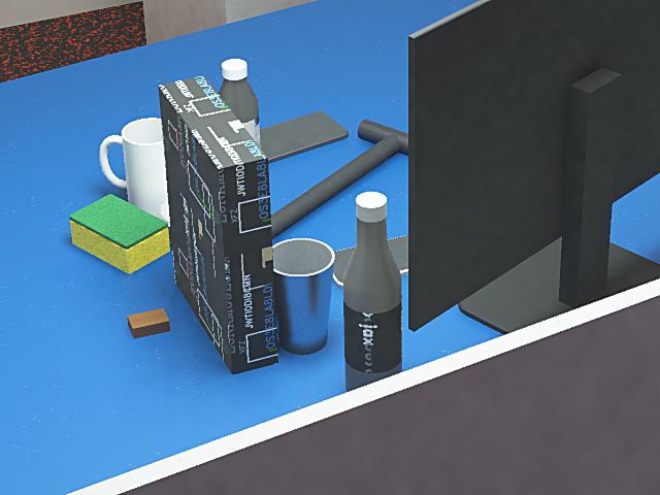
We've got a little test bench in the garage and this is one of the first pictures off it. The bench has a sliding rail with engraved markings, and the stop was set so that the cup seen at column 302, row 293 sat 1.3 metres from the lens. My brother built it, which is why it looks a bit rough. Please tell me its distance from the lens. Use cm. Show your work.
Depth ~ 130.0 cm (from the question)
There's nothing to calculate: the depth is 130.0 cm.
